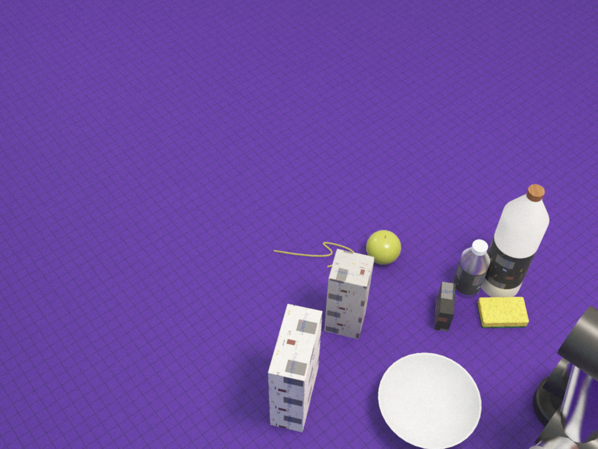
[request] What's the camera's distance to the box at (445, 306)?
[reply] Roughly 1.55 metres.
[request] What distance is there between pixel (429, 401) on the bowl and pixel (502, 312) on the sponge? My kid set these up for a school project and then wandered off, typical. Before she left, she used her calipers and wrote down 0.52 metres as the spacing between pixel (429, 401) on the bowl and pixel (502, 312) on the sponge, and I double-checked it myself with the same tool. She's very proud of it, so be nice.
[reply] 0.52 metres.
